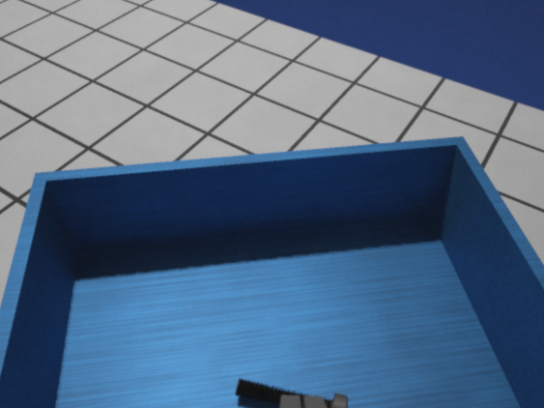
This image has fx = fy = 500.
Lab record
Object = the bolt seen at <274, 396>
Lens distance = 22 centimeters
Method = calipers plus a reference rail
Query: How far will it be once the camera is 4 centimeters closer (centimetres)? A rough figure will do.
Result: 18
